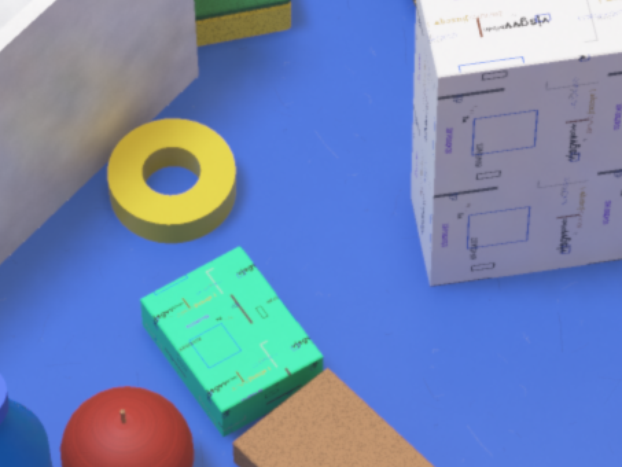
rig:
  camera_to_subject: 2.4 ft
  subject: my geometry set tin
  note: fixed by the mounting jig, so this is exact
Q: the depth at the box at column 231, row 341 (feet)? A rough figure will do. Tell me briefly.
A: Somewhere near 6 ft.
